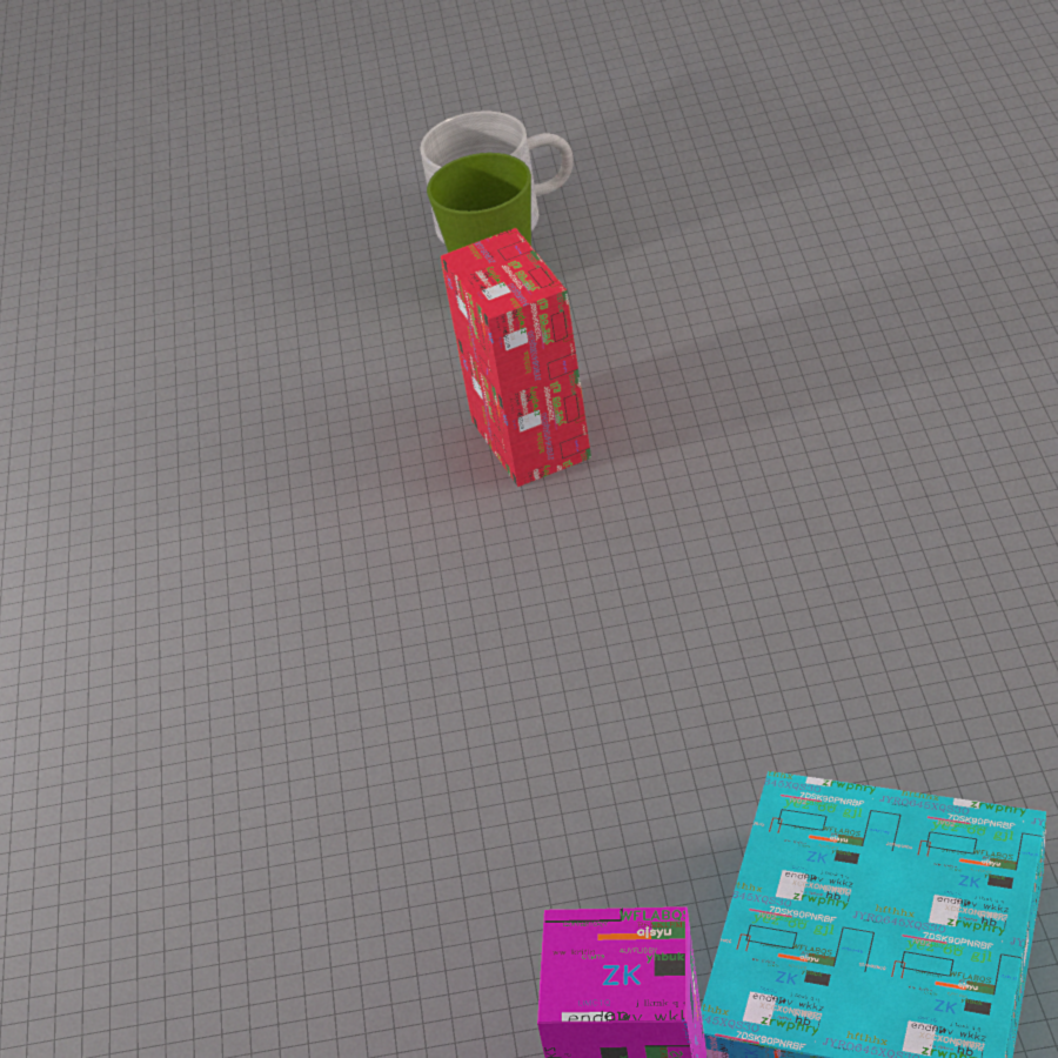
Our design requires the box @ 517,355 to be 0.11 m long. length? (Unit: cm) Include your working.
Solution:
Distance from the camera ~ 161.8 cm
Edges: (496, 235), (542, 476)
Size in the image = sqrt((542 - 496)**2 + (476 - 235)**2) = 245 px
Focal length ~ 2180 px
Real size = distance from the camera * size in the image / focal length = 161.8 * 245 / 2180 = 18.2 cm
